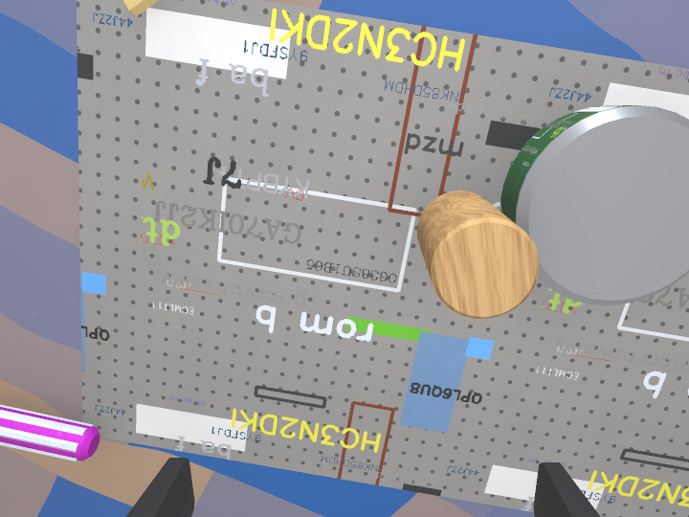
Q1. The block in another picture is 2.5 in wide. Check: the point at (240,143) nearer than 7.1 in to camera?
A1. no

